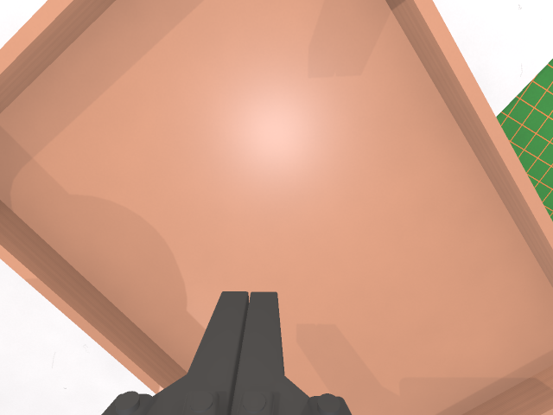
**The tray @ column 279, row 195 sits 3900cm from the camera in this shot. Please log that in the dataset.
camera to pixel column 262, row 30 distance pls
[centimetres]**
12.9cm

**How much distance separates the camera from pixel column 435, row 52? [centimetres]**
12cm

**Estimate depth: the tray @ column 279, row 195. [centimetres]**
Roughly 14.9cm. The 3900cm figure must have the wrong number or unit.

